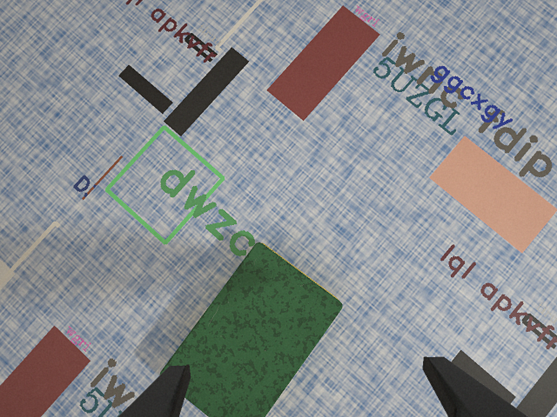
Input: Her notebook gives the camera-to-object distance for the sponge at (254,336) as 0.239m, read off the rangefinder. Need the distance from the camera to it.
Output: The camera is 0.239m from the sponge at (254,336).
